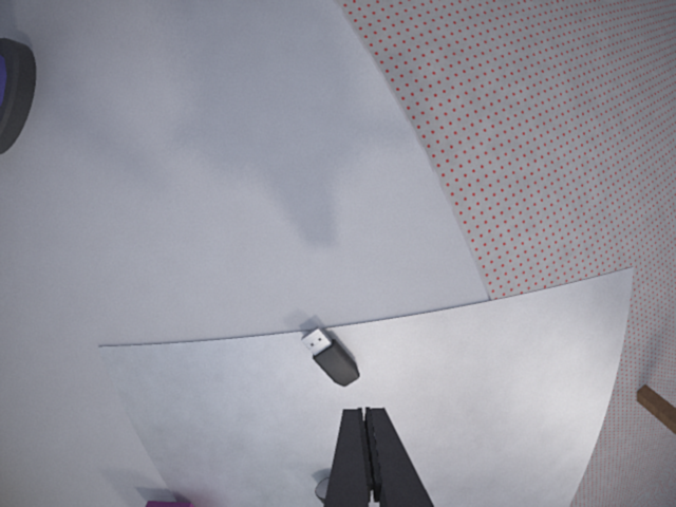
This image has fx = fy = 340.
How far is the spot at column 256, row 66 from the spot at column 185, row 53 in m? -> 0.044 m
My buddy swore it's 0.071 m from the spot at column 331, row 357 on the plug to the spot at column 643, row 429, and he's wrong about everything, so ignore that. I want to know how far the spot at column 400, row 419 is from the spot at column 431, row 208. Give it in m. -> 0.134 m
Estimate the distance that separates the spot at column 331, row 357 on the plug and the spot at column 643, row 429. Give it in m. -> 2.161 m
